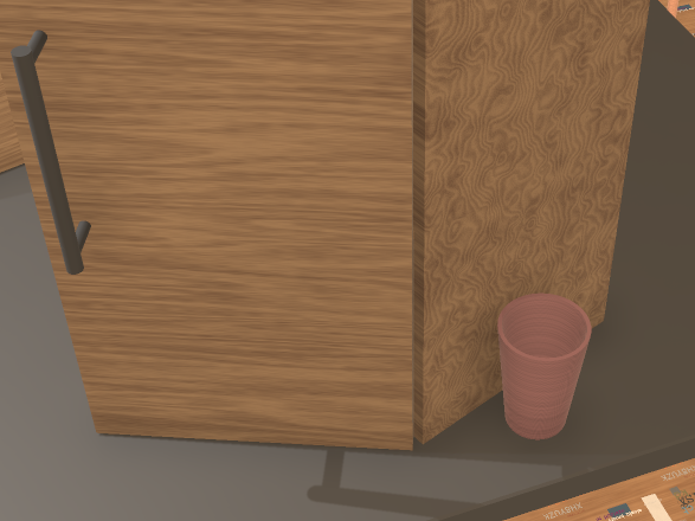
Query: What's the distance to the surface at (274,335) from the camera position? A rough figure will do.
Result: 0.87 meters
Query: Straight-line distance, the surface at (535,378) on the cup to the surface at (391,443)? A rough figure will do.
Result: 0.12 meters
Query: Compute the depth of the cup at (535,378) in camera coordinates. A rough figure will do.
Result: 0.89 meters
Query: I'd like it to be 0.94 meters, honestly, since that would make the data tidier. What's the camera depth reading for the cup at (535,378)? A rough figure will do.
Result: 0.89 meters
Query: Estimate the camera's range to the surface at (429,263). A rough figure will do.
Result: 0.83 meters
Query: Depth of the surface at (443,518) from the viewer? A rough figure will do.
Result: 0.9 meters
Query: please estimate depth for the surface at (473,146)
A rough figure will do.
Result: 0.79 meters
